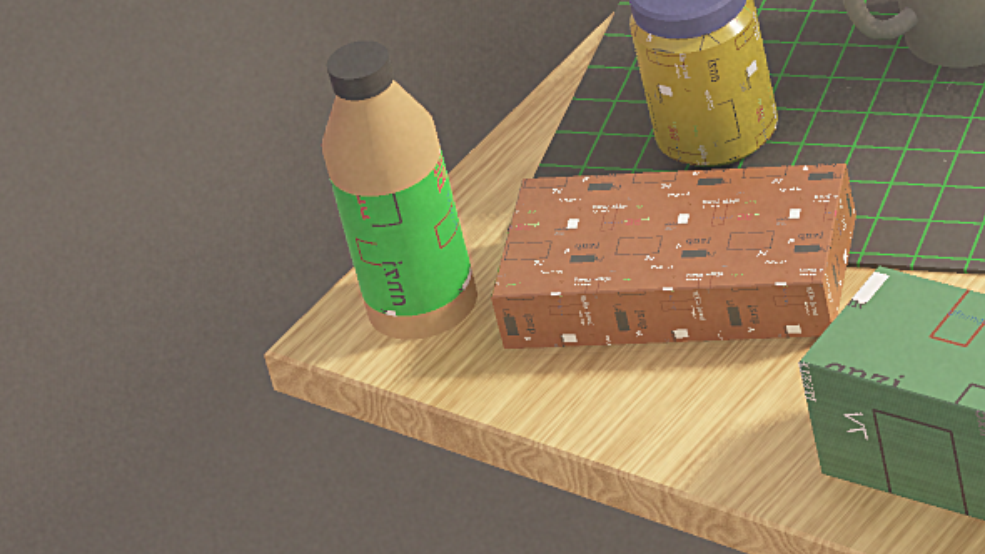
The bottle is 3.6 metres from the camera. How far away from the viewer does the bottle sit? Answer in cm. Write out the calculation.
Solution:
Depth ≈ 360.0 cm (your figure)
No estimate is needed, so the answer is 360.0 cm.
